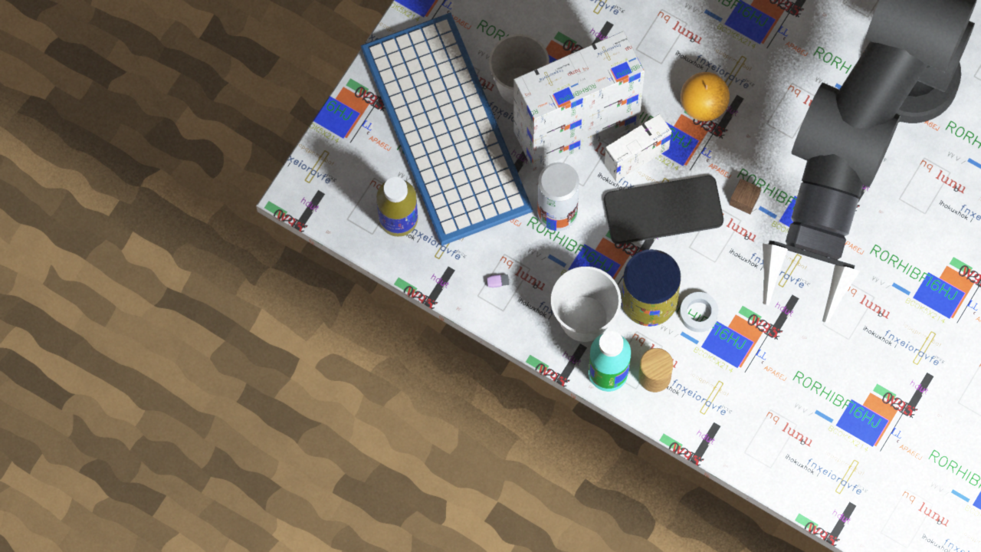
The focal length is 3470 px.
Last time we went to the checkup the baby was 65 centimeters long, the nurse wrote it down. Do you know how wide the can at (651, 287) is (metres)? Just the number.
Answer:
0.07
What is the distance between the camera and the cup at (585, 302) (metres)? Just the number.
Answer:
4.56
